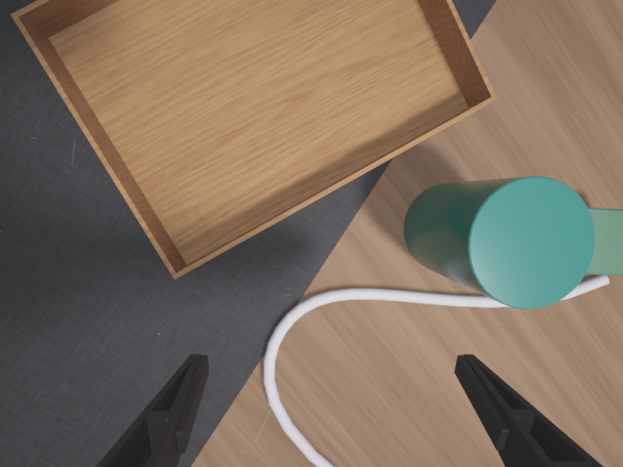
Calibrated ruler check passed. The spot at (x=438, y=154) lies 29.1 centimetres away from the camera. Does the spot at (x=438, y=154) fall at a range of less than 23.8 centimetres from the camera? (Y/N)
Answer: N
